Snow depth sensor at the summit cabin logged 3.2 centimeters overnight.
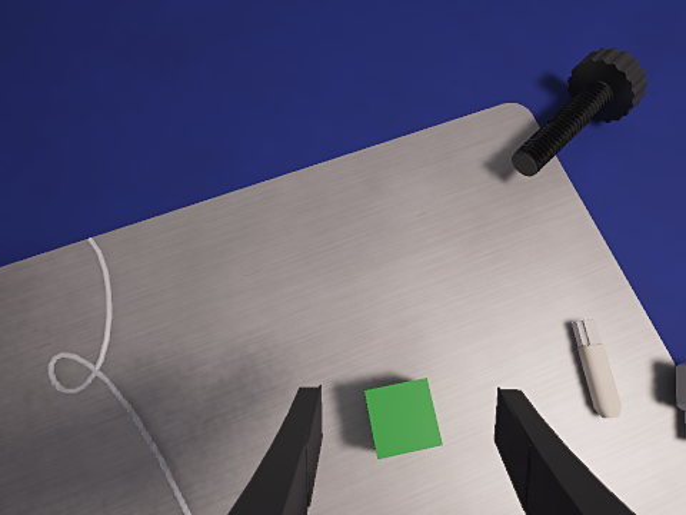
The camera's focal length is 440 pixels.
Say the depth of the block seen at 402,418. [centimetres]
Approx. 22.7 cm.
